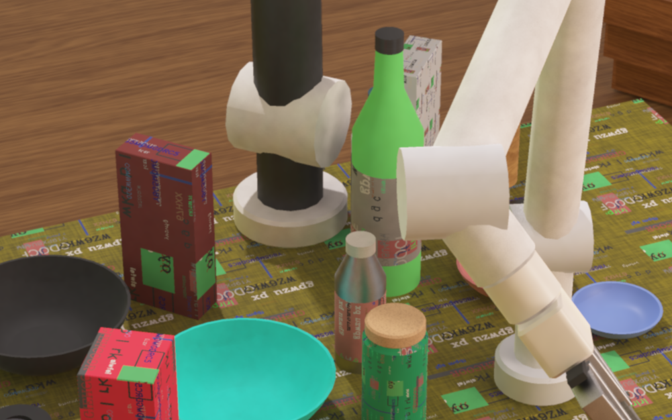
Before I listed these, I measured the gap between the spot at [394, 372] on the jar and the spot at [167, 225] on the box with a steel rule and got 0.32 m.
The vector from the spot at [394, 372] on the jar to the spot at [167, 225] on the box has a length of 0.32 m.
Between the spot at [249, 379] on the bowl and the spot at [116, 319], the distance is 0.16 m.
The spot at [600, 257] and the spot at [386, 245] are 0.26 m apart.
